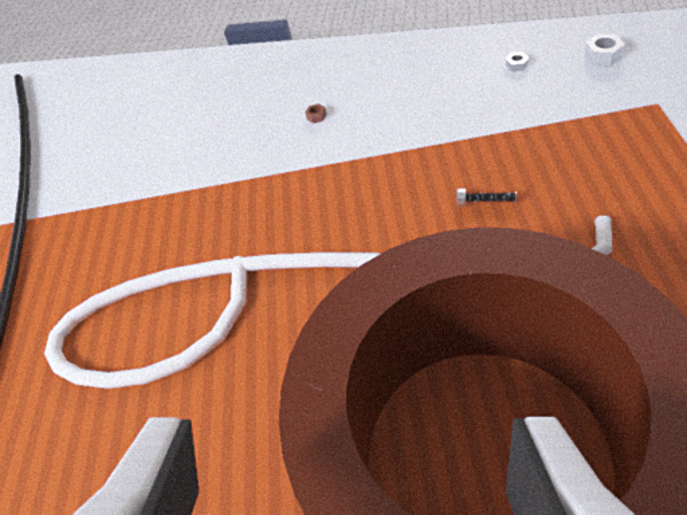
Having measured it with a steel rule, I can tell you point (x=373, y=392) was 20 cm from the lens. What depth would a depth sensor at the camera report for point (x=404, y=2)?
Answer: Approximately 208.4 cm
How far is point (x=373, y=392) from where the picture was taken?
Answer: 20 cm
